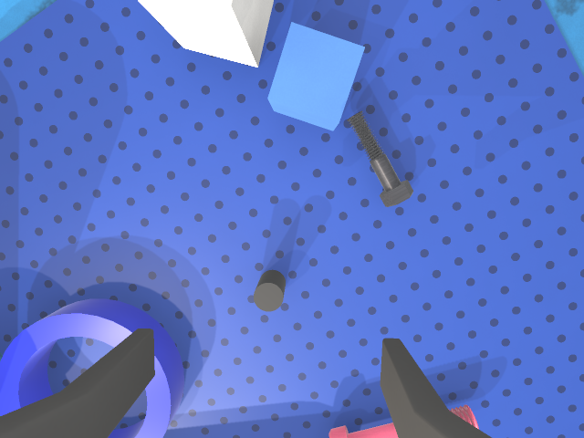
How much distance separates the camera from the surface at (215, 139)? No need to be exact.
I'd estimate 0.21 m.

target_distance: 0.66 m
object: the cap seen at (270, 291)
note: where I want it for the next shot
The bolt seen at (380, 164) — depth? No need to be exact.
Depth: 0.2 m.

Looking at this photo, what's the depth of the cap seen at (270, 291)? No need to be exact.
0.19 m.

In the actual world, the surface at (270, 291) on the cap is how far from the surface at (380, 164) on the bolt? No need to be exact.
About 0.09 m.

